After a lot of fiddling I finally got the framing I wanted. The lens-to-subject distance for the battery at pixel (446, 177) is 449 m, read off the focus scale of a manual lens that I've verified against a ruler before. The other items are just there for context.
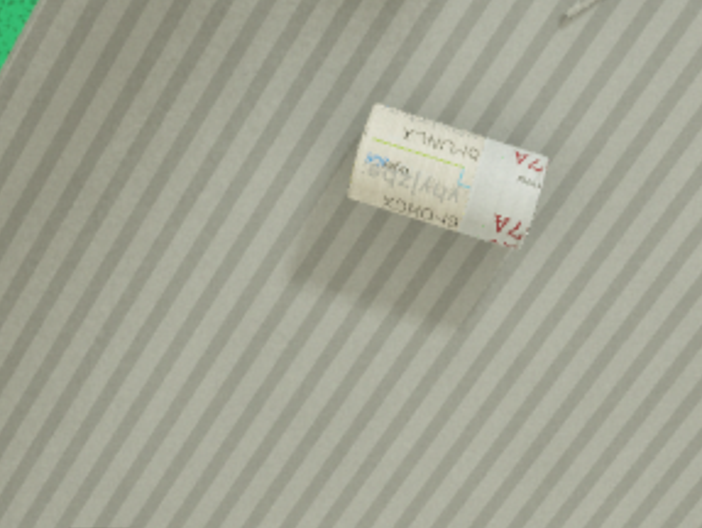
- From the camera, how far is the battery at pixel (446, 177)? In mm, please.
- 449 m can't be right. It looks like about 449 mm.
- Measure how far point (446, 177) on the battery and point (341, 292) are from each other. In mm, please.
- 72 mm
